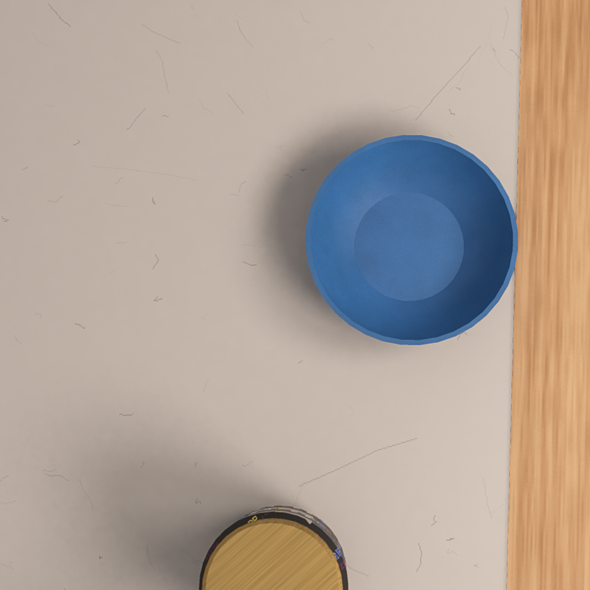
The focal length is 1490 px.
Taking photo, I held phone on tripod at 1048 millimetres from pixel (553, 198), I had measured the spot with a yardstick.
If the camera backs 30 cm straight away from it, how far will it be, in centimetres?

134.8 cm.

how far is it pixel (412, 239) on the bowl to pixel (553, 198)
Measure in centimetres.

10.4 cm.

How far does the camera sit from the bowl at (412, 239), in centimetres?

104.4 cm.

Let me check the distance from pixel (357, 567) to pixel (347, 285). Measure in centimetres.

19.5 cm.

